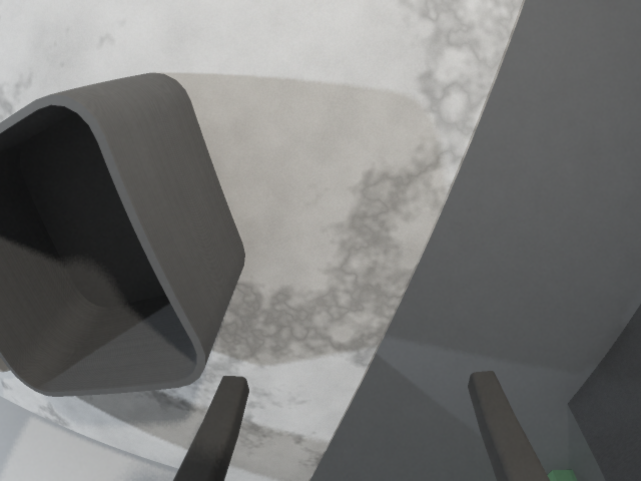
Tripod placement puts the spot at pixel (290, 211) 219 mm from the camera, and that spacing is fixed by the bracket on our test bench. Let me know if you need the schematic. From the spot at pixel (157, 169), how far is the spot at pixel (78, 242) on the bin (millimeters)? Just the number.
125
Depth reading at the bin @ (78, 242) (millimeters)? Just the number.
230
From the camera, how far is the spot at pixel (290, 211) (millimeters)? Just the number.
219
